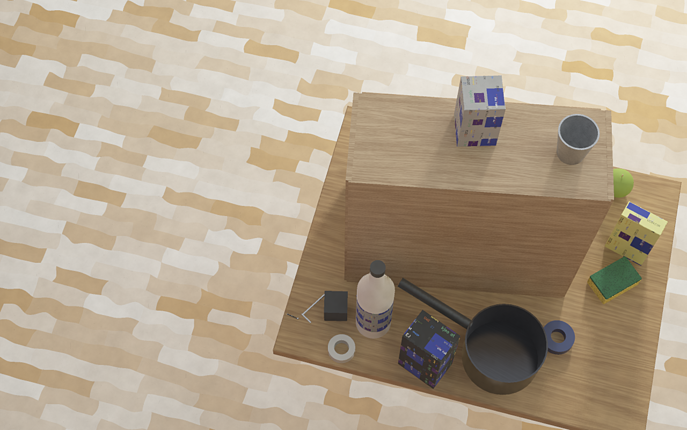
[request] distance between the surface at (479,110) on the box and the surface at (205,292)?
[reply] about 4.6 ft
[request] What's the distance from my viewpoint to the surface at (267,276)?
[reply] about 10.2 ft
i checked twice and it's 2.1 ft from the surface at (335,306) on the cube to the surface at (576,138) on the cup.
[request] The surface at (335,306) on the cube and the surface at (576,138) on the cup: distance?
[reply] 2.1 ft
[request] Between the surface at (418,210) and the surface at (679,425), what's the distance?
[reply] about 4.2 ft
